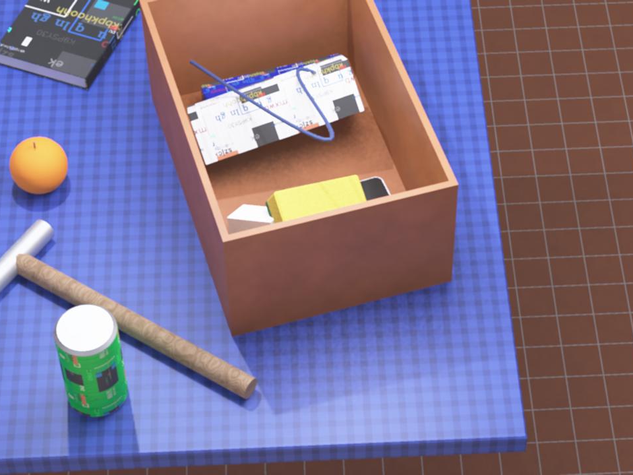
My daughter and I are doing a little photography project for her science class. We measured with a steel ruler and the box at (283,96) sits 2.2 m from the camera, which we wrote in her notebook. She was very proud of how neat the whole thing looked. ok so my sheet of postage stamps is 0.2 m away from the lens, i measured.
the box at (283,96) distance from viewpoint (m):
2.2
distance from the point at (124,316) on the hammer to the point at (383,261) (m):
0.31
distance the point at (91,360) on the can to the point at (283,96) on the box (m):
0.44
